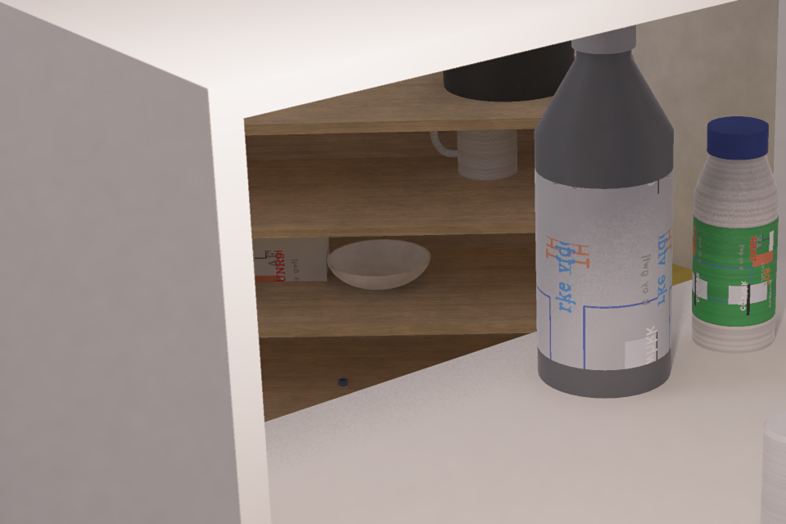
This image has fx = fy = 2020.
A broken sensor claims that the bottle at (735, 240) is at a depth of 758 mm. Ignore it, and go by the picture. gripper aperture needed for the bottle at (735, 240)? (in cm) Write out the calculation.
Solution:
Distance from the camera ~ 100.3 cm
Endpoints: (692, 234), (777, 236)
Size in the image = sqrt((777 - 692)**2 + (236 - 234)**2) = 85 px
Physical size = distance from the camera * size in the image / focal length = 100.3 * 85 / 2020 = 4.2 cm
